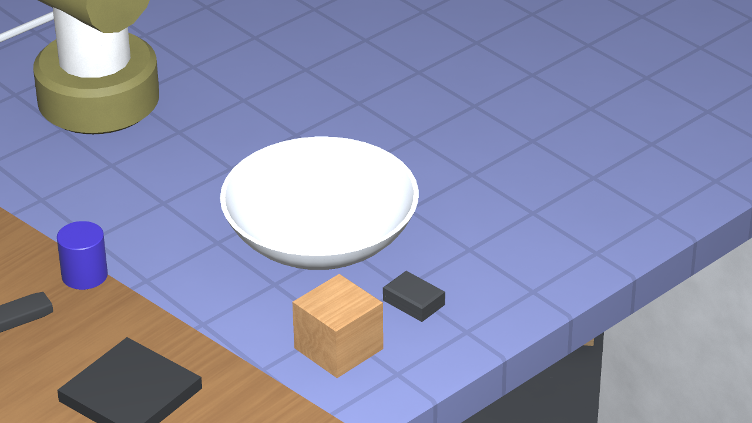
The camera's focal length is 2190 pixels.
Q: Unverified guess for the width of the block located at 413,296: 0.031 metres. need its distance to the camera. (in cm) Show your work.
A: True size ≈ 2.2 cm
Endpoints: (405, 312), (423, 279)
Size in pixels = √((423 - 405)² + (312 - 279)²) = 38 px
Depth = focal length · true size / size in pixels = 2190 · 2.2 / 38 = 126.8 cm
